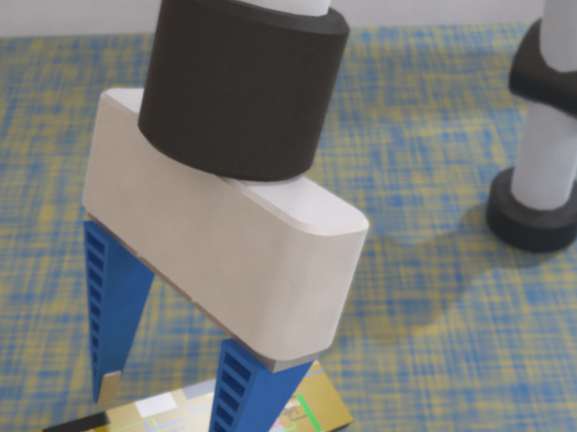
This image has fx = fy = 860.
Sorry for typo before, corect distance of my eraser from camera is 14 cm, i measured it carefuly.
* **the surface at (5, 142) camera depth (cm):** 78
